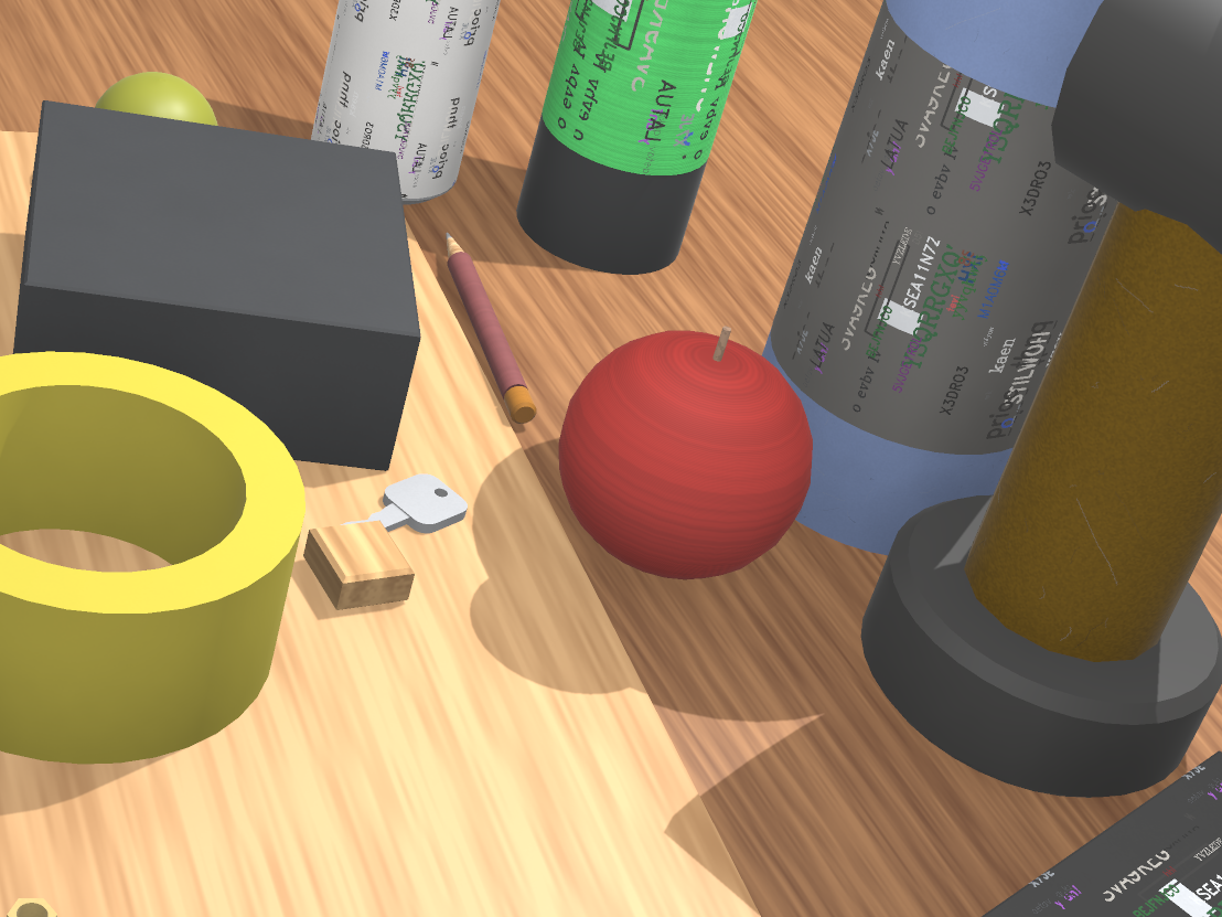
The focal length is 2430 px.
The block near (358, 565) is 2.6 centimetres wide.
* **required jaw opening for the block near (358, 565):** 2.6 centimetres
